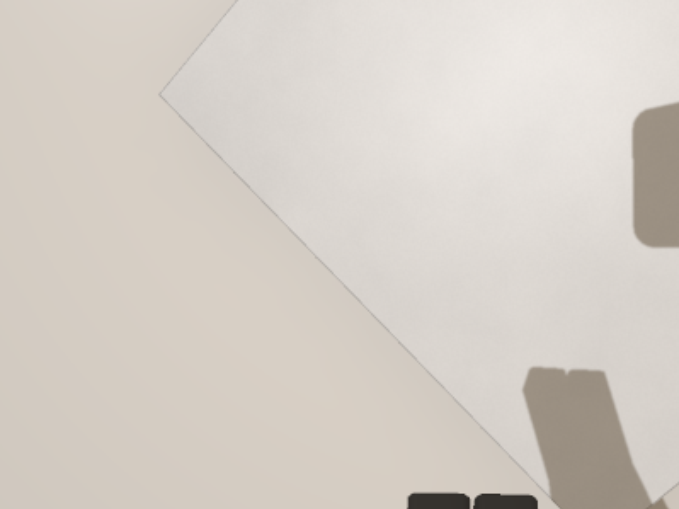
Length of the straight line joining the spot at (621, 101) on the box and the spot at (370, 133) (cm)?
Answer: 7
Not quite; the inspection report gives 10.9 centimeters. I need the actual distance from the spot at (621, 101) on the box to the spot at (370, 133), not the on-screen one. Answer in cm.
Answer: 10.9
